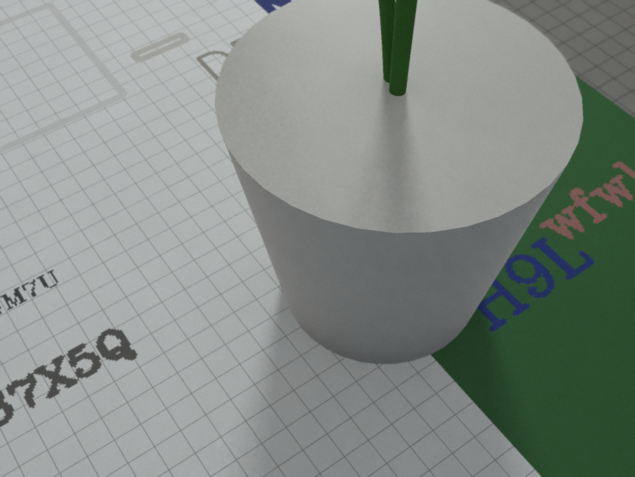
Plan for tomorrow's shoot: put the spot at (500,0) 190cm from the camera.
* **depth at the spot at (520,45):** 21cm
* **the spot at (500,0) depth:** 148cm
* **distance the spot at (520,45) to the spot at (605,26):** 135cm
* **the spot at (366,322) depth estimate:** 21cm
